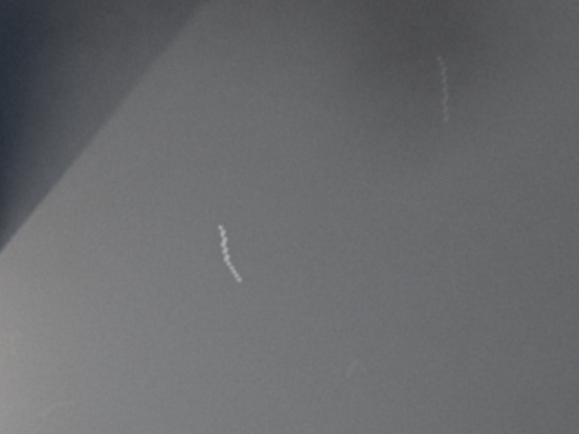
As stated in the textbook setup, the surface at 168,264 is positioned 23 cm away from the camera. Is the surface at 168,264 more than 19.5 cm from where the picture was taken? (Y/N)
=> Y
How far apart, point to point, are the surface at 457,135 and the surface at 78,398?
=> 10.9 cm
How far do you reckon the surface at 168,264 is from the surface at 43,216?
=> It comes to 2.9 cm.
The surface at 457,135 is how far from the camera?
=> The camera is 21.2 cm from the surface at 457,135.
